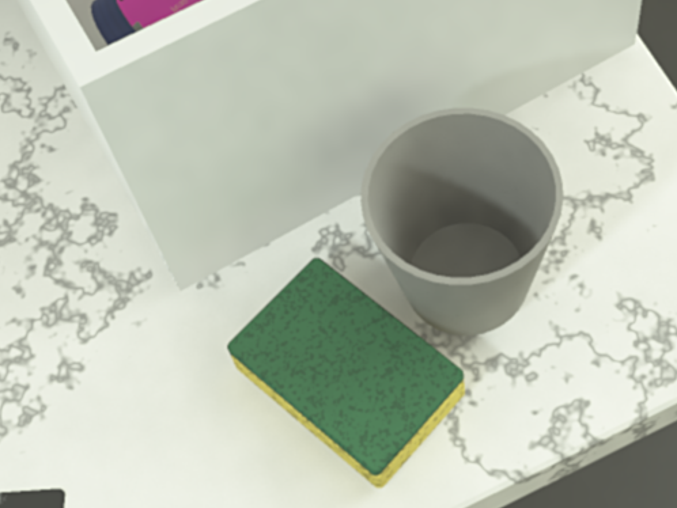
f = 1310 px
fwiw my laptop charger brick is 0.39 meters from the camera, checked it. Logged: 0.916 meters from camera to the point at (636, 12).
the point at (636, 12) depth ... 0.916 meters.
